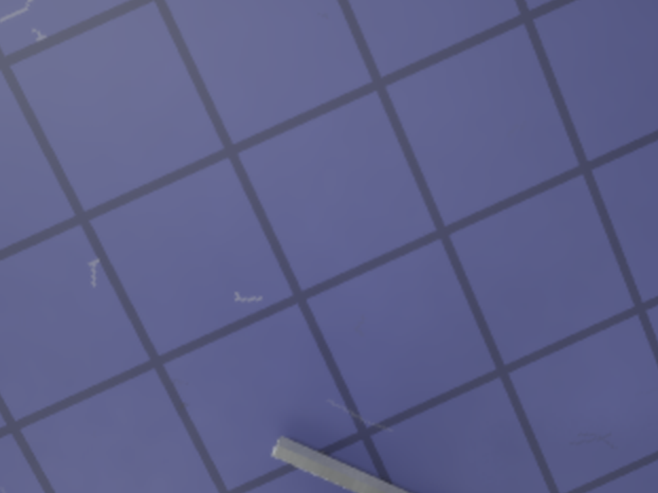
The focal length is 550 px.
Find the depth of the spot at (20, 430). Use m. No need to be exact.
Approx. 0.12 m.
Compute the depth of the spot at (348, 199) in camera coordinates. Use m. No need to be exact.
Approx. 0.11 m.
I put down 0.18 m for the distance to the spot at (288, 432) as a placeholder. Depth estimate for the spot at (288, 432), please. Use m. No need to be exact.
Approx. 0.12 m.
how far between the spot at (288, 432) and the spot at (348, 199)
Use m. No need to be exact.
Approx. 0.05 m.
